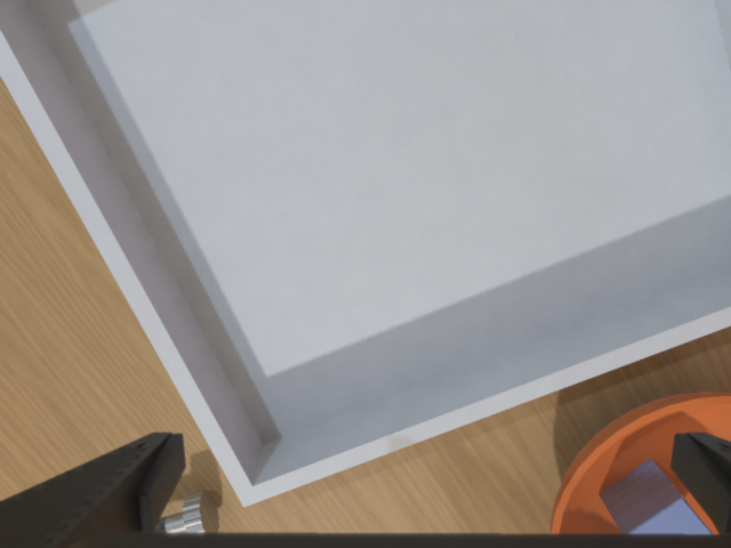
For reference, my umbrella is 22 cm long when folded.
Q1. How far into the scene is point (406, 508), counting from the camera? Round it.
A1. About 26 cm

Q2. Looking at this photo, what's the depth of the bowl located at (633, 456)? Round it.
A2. About 25 cm

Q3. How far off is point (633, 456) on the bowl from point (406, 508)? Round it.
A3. About 9 cm

